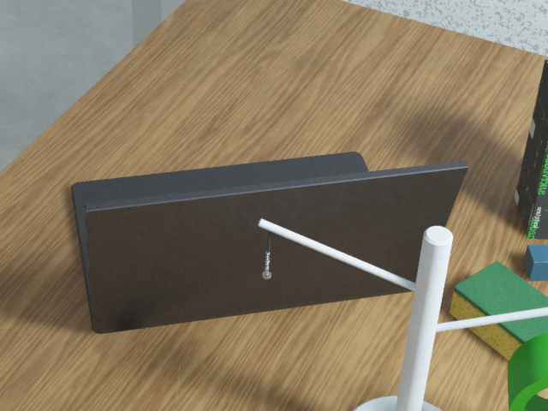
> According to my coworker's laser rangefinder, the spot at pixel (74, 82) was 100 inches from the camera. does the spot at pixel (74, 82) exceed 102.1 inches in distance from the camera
nope
